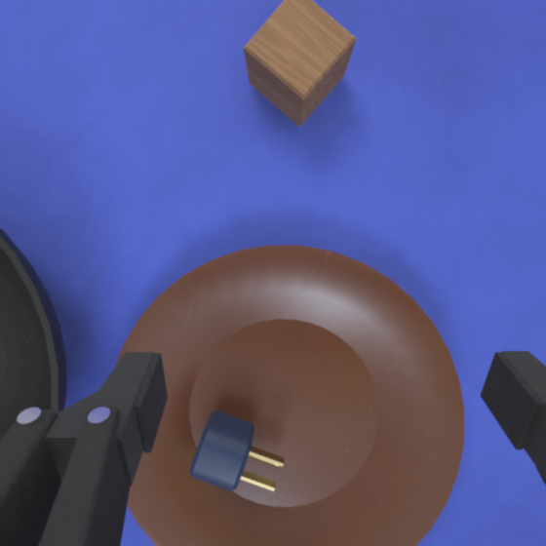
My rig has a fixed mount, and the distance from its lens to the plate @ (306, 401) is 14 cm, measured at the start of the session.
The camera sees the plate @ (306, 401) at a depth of 14 cm.
